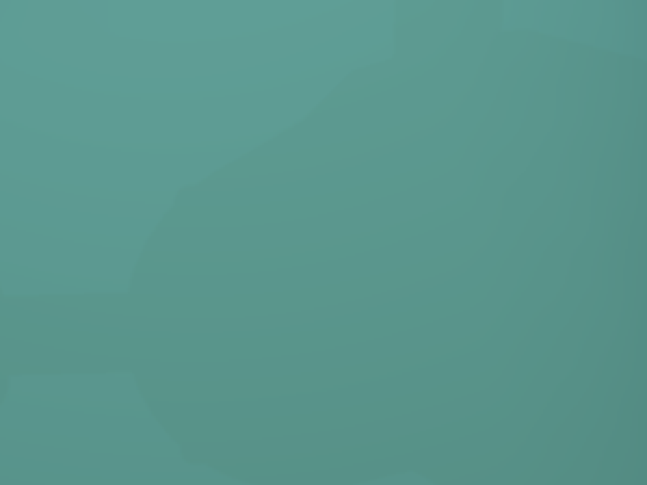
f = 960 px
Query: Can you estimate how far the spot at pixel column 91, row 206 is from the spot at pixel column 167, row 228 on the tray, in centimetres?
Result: Around 1.3cm
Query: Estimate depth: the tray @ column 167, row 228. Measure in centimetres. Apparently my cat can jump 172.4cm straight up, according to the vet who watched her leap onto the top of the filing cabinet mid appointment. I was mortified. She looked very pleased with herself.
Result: Around 15.6cm
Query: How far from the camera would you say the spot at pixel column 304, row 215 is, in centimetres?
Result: Around 15.8cm
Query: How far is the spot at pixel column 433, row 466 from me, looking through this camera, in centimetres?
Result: Around 17.4cm
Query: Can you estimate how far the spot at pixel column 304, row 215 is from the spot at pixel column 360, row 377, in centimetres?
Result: Around 3.1cm
